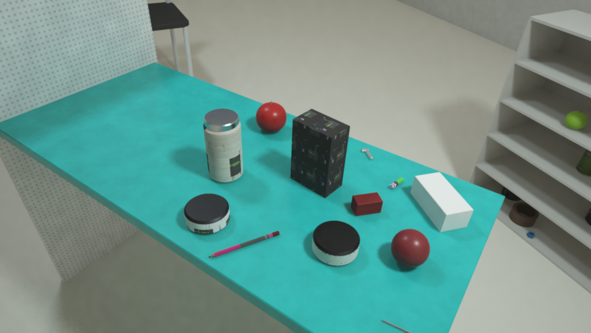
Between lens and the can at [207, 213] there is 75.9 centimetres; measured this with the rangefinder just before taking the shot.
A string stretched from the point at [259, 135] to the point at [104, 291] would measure 83.1 centimetres.
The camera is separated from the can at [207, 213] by 75.9 centimetres.
